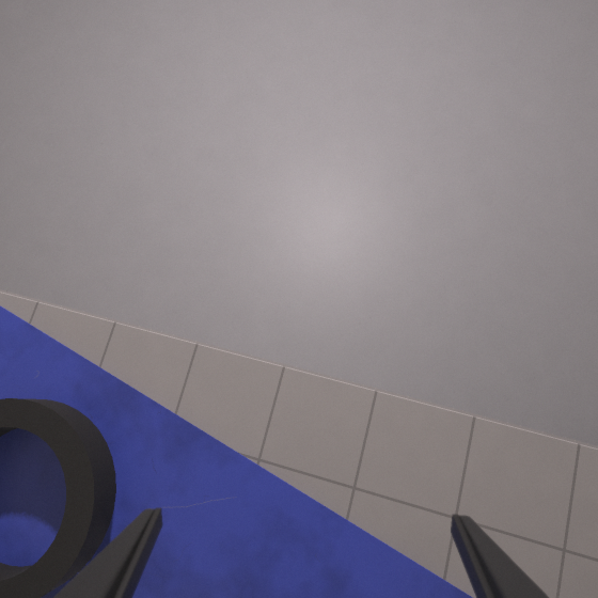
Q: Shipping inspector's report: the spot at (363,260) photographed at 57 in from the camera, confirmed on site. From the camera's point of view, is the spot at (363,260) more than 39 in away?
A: Yep
